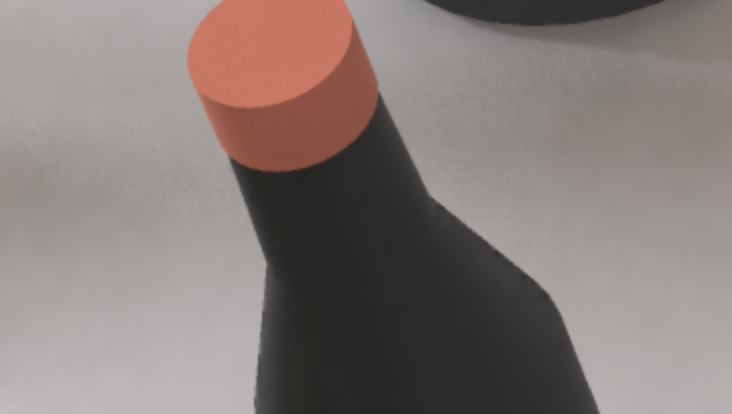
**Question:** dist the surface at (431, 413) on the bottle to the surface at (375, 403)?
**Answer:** 10 mm.

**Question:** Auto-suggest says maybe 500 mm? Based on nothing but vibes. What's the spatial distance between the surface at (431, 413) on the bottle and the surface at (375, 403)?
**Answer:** 10 mm.

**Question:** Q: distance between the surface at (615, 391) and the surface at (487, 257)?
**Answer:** 193 mm.

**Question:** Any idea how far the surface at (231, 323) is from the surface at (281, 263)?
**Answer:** 254 mm.

